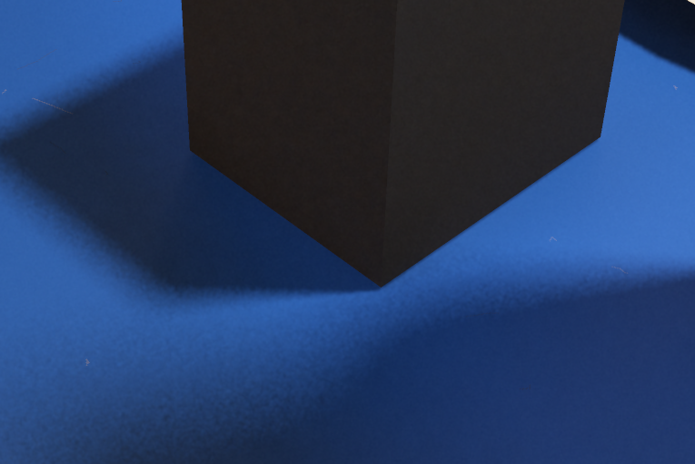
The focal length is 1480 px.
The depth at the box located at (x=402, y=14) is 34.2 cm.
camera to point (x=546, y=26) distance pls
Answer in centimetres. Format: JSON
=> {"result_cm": 39.3}
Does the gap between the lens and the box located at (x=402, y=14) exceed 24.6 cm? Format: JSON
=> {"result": true}
